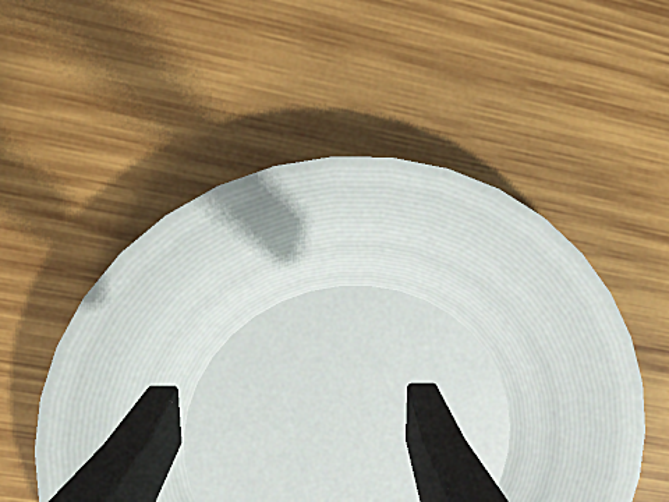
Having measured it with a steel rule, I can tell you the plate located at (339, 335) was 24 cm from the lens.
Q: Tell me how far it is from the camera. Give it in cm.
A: 24
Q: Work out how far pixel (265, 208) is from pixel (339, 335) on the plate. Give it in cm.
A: 6.3
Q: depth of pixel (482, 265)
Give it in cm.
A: 23
